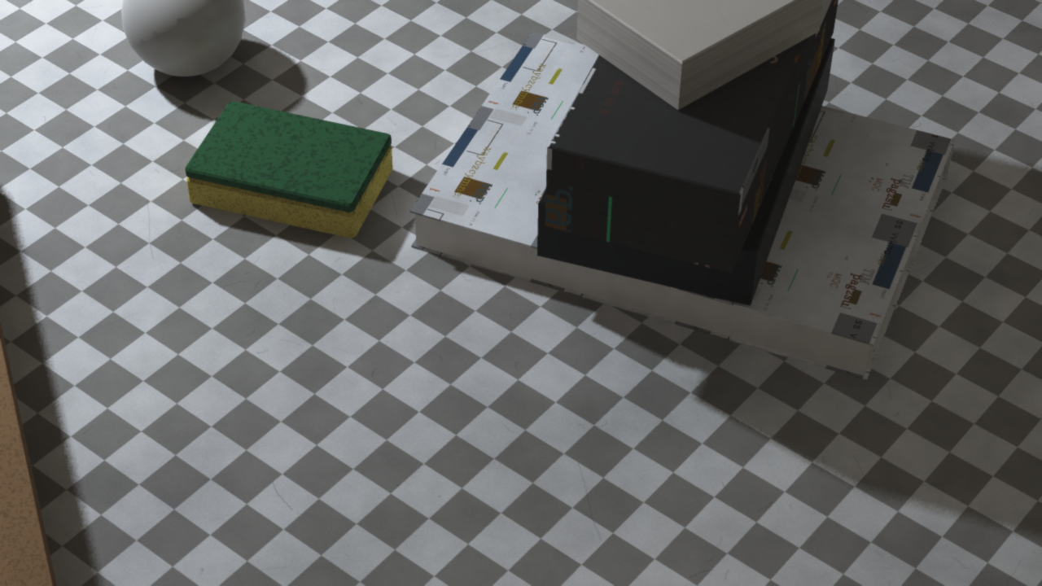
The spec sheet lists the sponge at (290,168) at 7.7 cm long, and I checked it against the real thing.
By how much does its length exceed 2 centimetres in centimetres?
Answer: 5.7 centimetres
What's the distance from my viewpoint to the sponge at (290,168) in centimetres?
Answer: 80.6 centimetres
